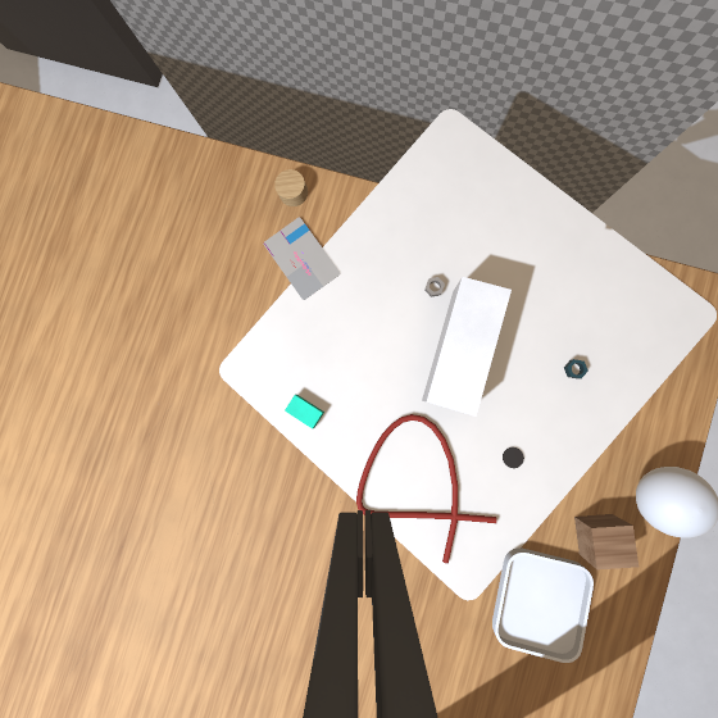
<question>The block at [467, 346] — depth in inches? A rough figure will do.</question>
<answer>16in</answer>
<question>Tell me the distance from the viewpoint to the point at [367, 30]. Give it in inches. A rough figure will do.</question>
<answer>29in</answer>
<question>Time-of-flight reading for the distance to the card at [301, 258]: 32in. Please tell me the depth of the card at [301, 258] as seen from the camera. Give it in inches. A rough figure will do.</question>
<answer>32in</answer>
